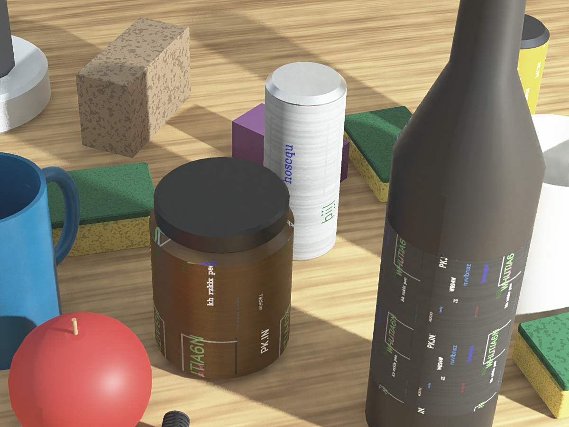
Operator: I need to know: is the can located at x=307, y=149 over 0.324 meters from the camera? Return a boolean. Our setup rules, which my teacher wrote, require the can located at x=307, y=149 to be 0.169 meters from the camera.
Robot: True
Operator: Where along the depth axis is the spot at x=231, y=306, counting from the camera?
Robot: 0.631 meters
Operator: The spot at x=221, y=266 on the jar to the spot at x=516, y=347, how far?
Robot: 0.202 meters
